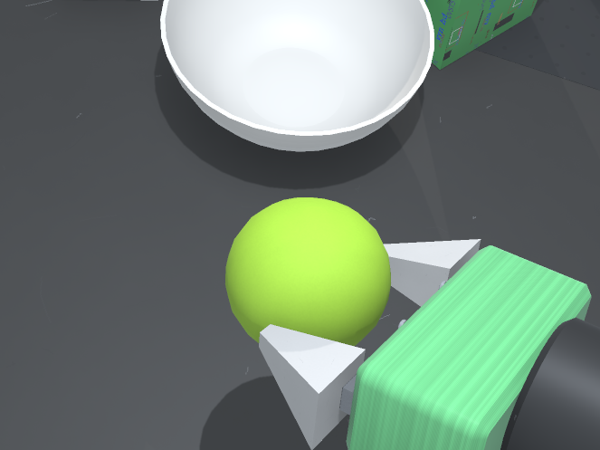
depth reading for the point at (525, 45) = 69.4 centimeters
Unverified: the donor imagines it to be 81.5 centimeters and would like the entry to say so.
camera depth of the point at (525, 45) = 69.4 centimeters
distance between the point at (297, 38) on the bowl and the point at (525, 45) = 17.4 centimeters
